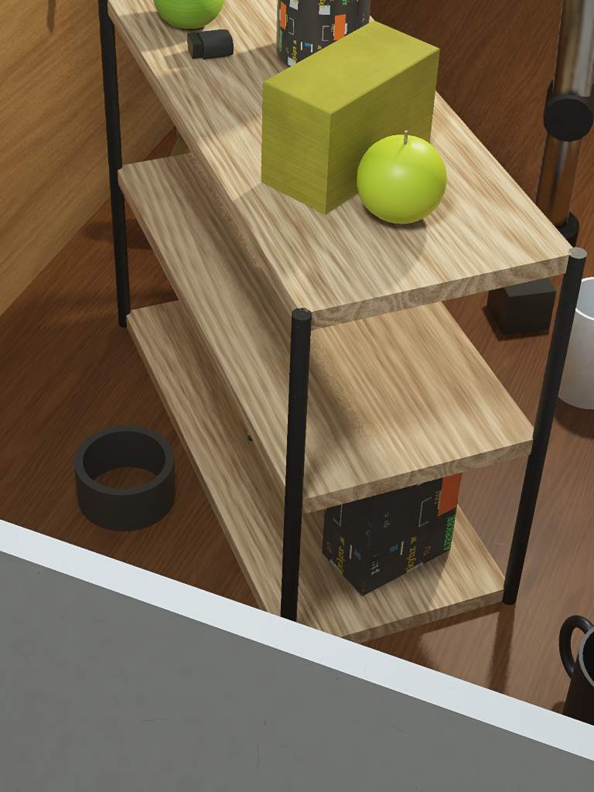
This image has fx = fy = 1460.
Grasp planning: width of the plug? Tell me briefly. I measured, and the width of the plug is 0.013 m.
From what you told me, 0.013 m.
